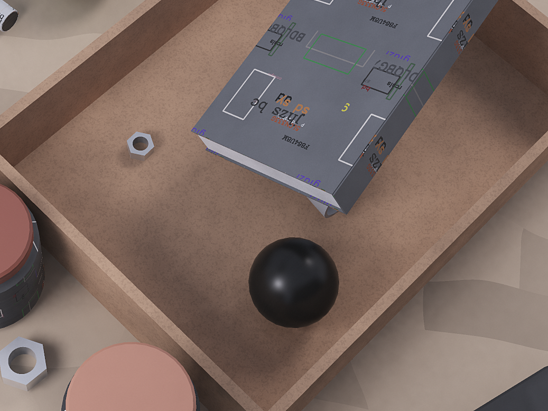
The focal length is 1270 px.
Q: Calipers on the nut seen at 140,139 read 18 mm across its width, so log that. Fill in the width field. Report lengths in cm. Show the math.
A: Actual span = 1.8 cm, as given
Answer: 1.8 cm
